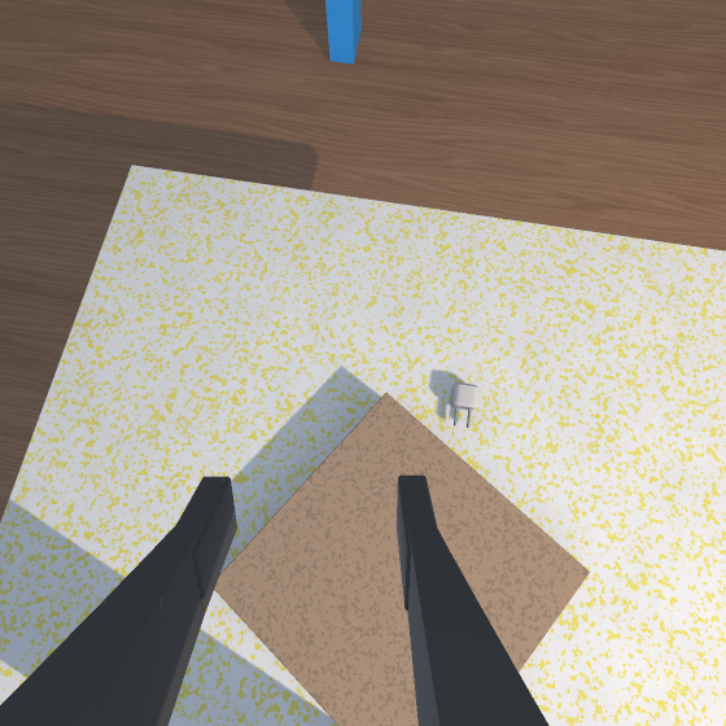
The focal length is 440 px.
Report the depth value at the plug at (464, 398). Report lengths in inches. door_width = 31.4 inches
16.7
